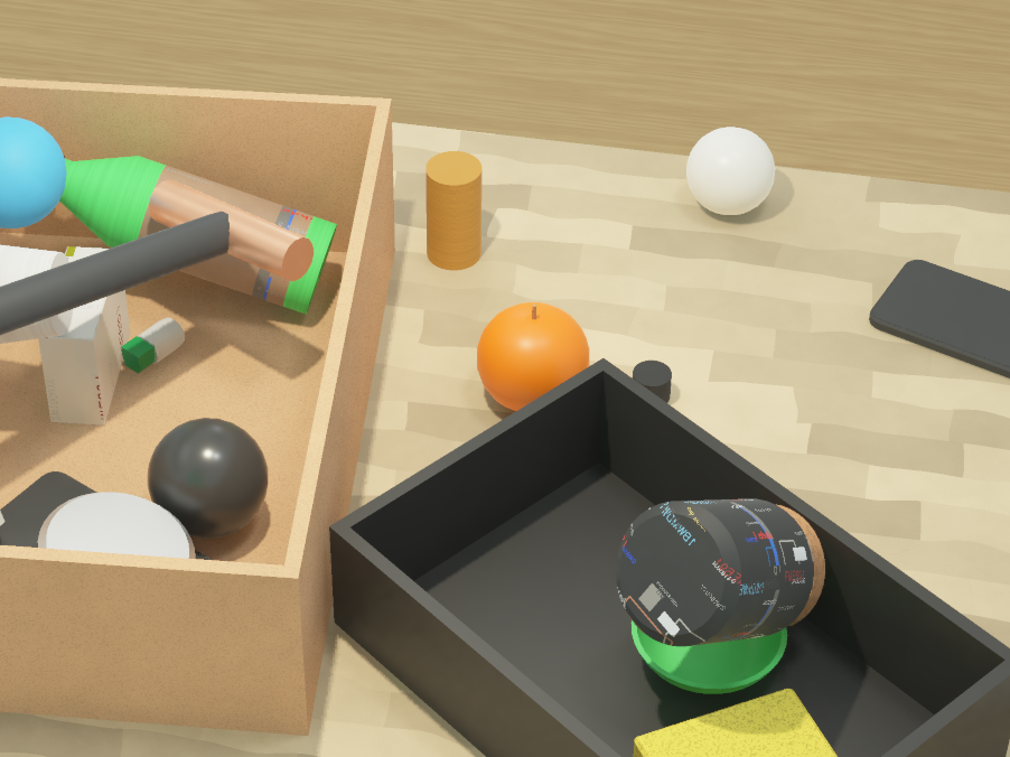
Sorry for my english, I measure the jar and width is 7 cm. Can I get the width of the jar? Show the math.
Actual size ~ 7.0 cm (given)
So the width is 7.0 cm.
